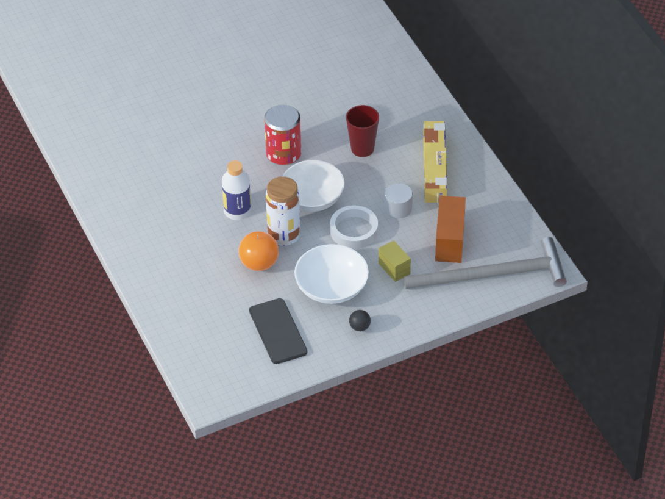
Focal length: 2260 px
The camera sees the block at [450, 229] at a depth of 4.45 metres.
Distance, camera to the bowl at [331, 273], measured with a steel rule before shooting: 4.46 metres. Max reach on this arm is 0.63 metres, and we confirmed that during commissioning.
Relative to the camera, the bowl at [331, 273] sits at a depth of 4.46 metres.
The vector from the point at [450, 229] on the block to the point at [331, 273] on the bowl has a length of 0.25 metres.
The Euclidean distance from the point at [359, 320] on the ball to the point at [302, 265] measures 0.19 metres.
